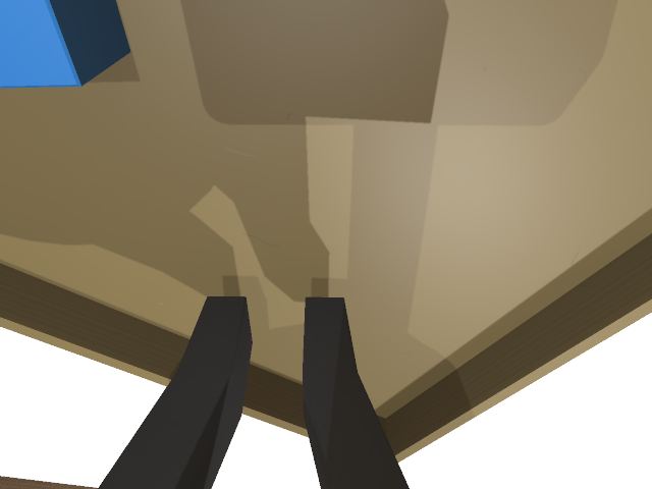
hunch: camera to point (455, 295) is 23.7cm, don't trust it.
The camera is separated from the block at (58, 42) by 6.3cm.
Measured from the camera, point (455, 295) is 12.1cm away.
